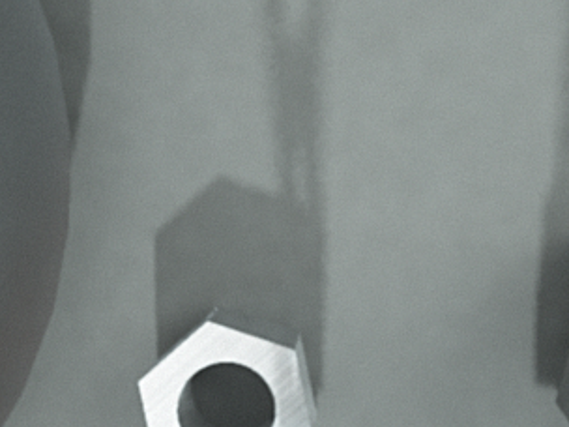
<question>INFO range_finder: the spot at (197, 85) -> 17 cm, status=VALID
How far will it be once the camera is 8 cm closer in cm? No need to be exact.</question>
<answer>9</answer>
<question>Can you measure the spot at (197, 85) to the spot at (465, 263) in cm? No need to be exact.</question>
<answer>6</answer>
